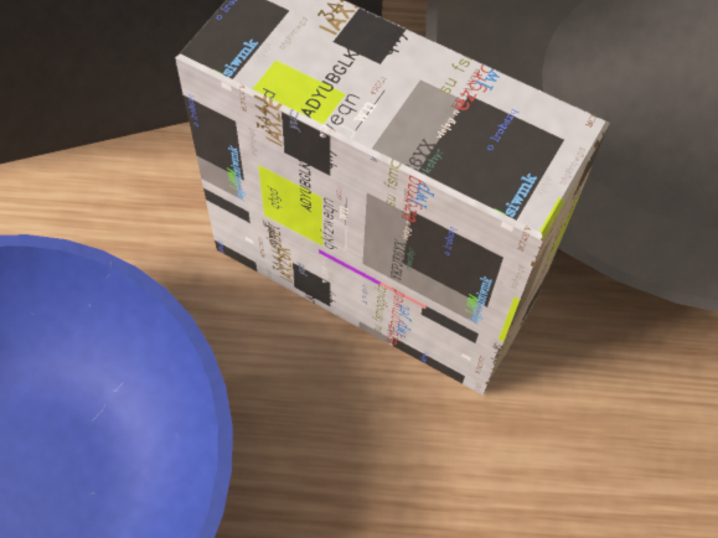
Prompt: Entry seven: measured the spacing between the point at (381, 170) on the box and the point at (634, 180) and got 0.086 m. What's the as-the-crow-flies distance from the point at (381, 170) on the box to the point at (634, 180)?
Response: 0.086 m

